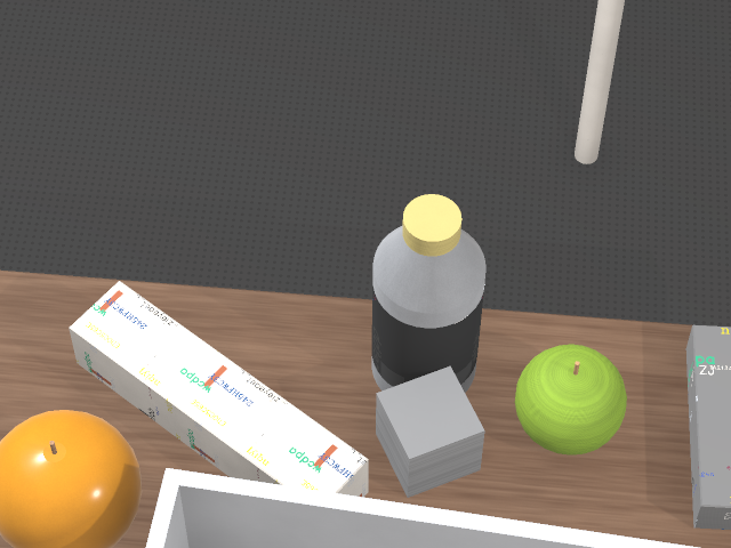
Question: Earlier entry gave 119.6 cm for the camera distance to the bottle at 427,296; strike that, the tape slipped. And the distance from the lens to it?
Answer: 98.7 cm

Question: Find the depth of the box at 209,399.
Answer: 103.2 cm

